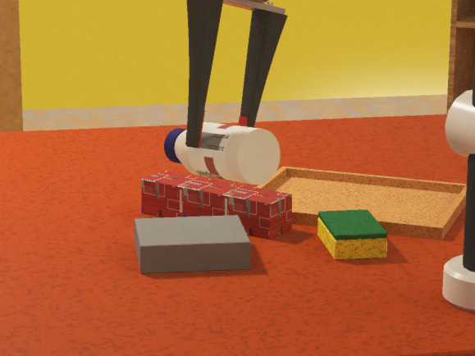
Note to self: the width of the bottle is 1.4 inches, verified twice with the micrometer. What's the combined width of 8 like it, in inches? 11.2 inches.
